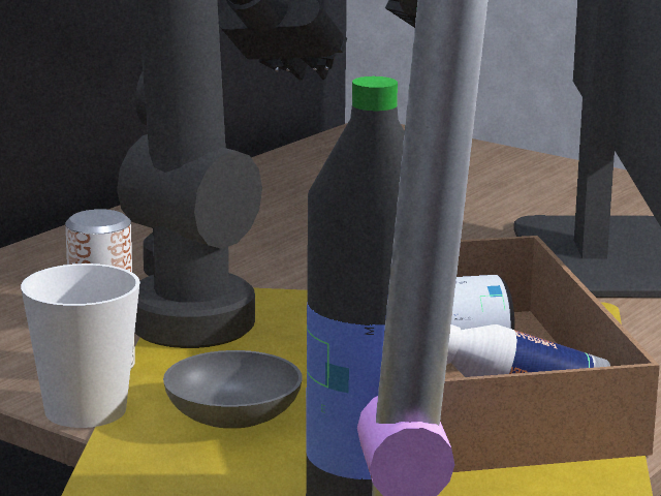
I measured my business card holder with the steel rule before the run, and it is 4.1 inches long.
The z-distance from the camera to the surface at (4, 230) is 72 inches.
